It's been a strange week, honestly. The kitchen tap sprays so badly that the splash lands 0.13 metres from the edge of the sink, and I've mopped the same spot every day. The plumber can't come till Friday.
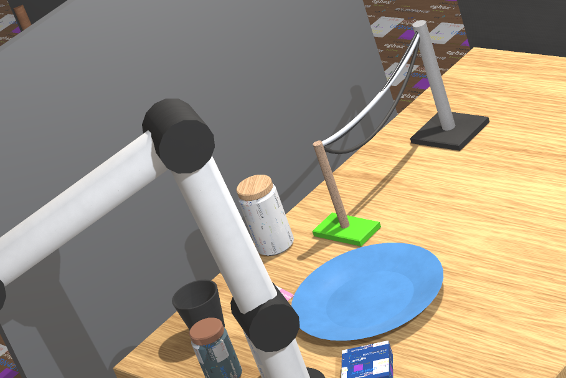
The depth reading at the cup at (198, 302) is 2.72 metres.
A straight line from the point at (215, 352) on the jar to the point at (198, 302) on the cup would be 0.22 metres long.
